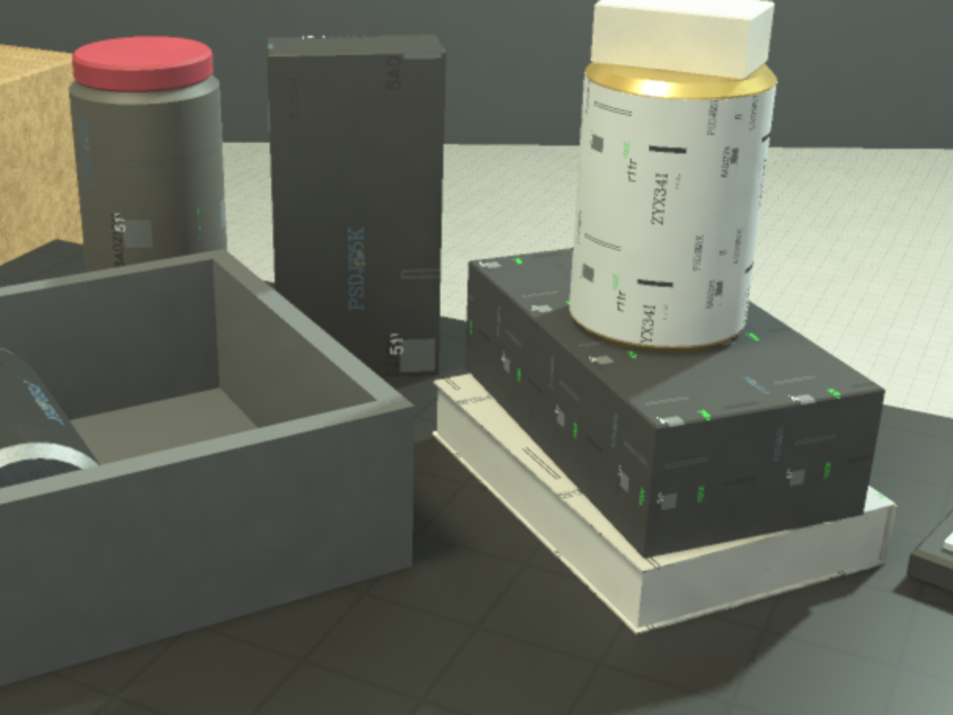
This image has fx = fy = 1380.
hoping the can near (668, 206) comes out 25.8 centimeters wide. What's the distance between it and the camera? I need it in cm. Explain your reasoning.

True span ~ 7.1 cm
Opposite edges: (577, 199), (759, 211)
Apparent span = sqrt((759 - 577)**2 + (211 - 199)**2) = 182 px
Depth = focal length * true span / apparent span = 1380 * 7.1 / 182 = 53.8 cm
